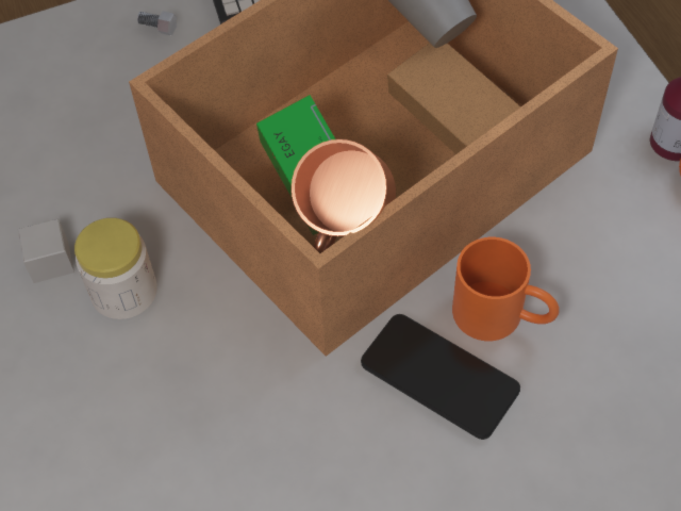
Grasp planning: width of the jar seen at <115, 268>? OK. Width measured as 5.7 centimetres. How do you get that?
Actual size = 5.7 cm (your figure)
There's nothing to calculate: the width is 5.7 cm.
